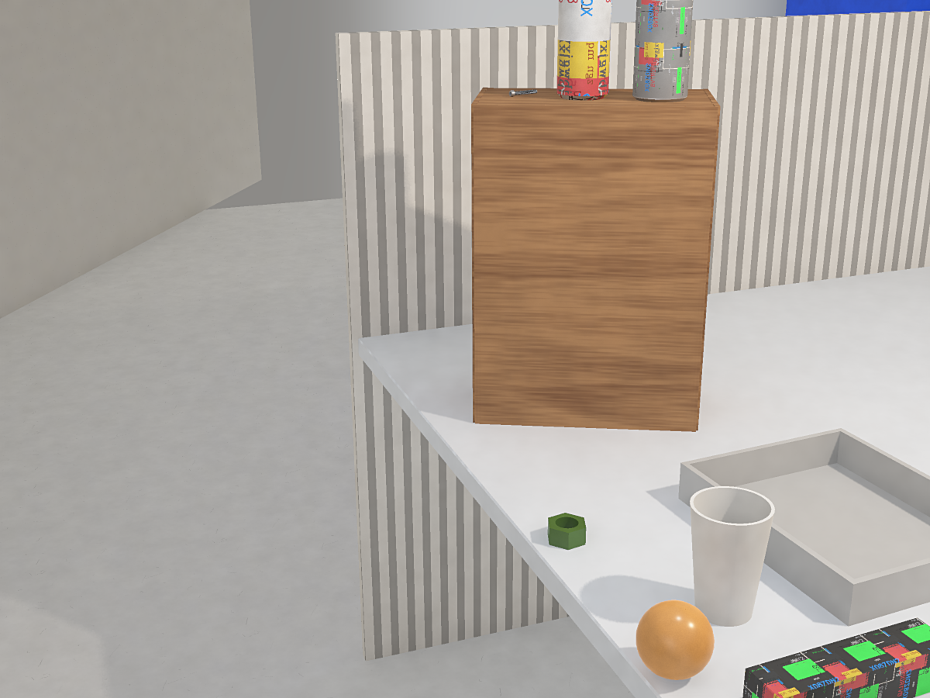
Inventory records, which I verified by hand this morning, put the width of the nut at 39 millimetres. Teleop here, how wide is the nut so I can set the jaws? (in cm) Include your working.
True size = 3.9 cm (your figure)
There's nothing to calculate: the width is 3.9 cm.
